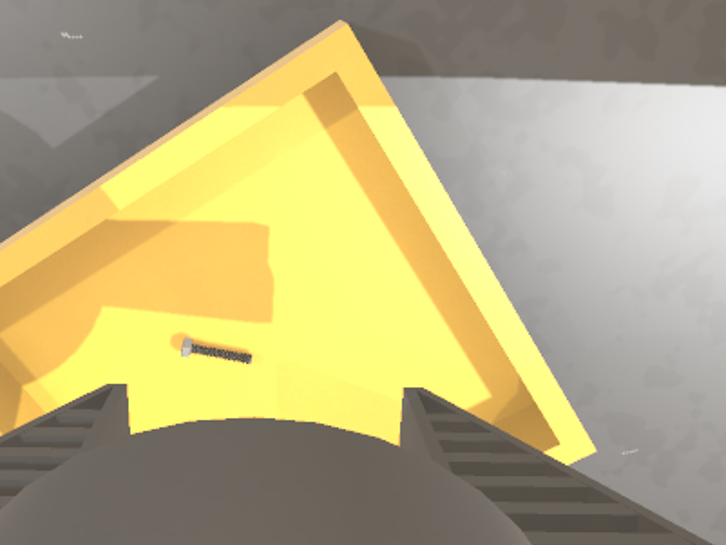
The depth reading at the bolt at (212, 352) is 6.5 in.
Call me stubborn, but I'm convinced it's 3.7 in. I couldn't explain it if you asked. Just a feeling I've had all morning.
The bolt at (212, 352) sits 6.5 in from the camera.
